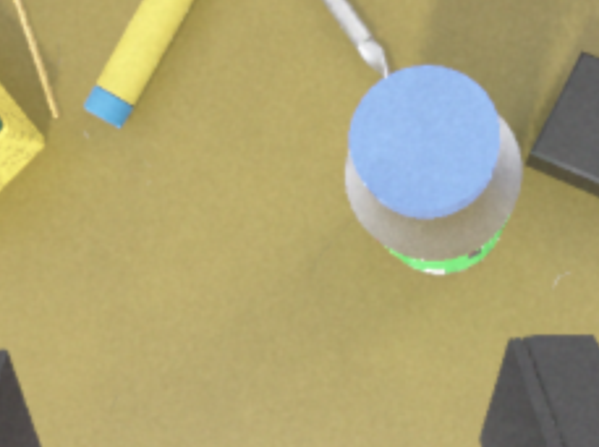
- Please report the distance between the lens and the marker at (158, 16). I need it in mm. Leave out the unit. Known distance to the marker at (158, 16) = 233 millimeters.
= 233
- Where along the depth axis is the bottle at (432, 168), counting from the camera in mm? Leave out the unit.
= 121
